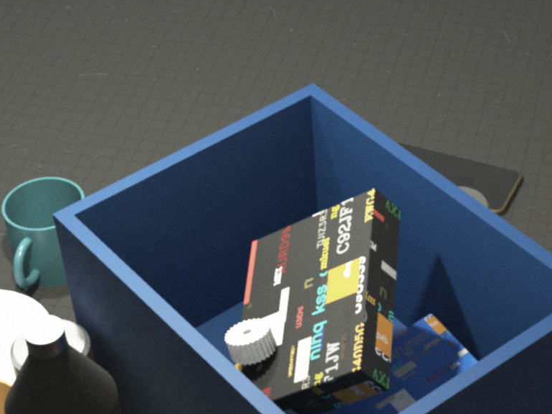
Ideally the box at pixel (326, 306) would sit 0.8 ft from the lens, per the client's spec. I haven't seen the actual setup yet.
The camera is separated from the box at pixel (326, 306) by 4.3 ft.
